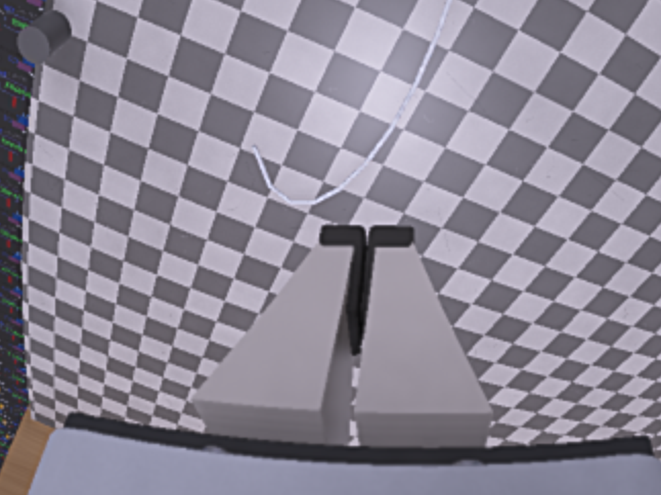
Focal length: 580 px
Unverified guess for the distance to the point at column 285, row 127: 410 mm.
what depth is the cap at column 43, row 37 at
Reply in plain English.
The scene depth at the cap at column 43, row 37 is 315 mm.
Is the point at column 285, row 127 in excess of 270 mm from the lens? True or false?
true
